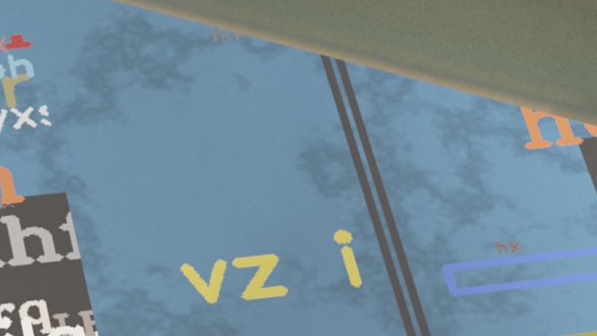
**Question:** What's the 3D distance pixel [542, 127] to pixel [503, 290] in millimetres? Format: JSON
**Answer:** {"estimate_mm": 75}

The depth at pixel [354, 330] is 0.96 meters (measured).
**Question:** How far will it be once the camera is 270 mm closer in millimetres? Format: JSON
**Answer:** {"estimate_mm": 690}

